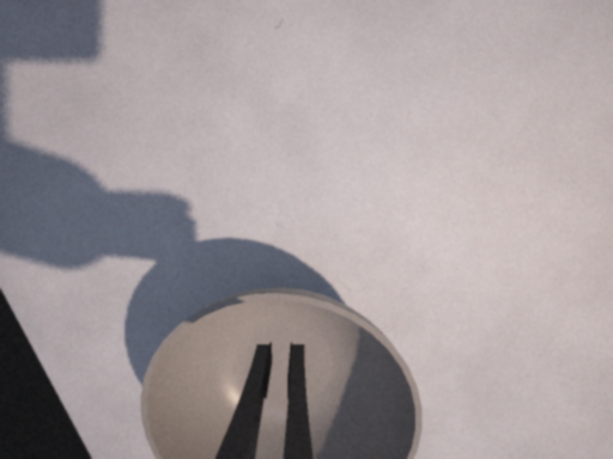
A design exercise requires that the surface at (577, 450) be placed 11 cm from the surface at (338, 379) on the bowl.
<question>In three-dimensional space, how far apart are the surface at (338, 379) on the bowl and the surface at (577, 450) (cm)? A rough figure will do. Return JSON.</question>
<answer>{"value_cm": 16}</answer>
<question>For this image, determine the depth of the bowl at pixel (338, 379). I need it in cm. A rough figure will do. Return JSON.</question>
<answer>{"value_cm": 21}</answer>
